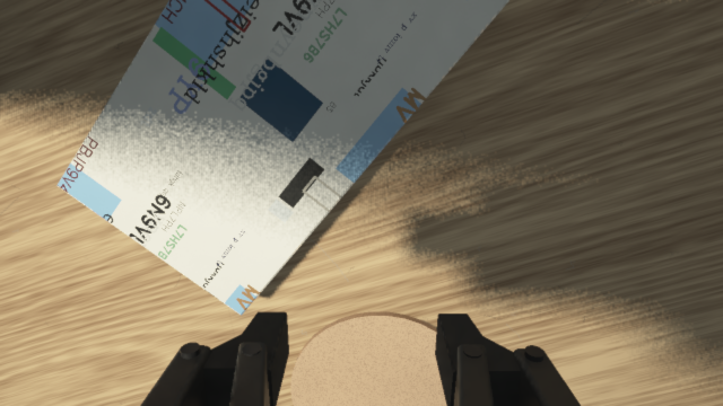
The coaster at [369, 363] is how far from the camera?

roughly 25.5 cm

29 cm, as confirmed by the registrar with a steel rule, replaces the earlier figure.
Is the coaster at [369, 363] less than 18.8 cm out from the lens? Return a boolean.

false

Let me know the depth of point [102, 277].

roughly 28.7 cm

